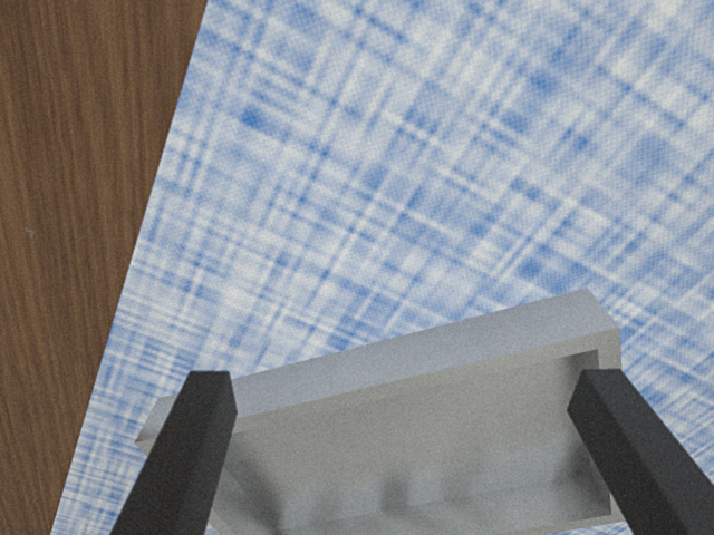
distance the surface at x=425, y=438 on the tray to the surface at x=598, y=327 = 9.8 cm
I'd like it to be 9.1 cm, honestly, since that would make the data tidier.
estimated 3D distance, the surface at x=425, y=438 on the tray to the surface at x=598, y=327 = 9.8 cm
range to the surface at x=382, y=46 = 12.2 cm
